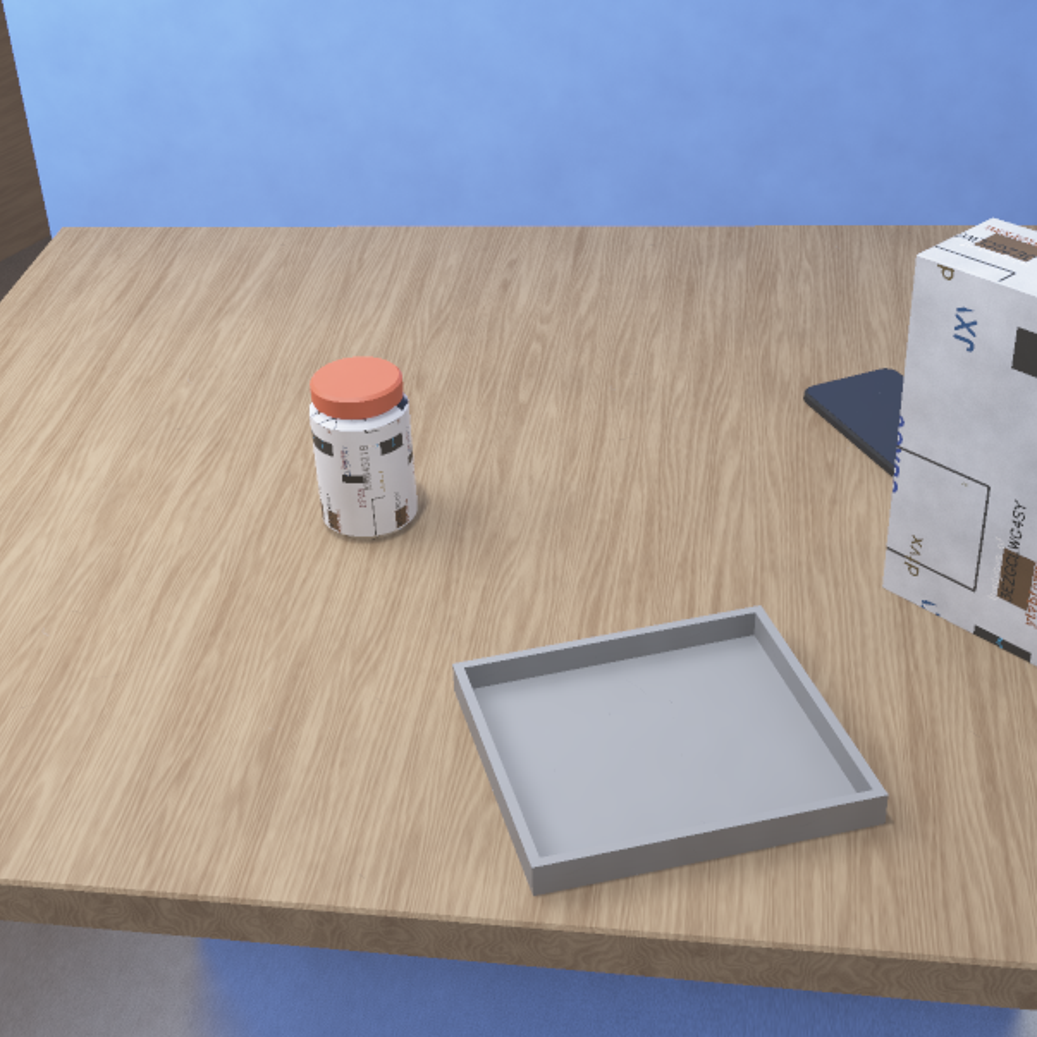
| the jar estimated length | 11 cm |
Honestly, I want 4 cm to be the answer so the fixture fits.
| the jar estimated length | 11 cm |
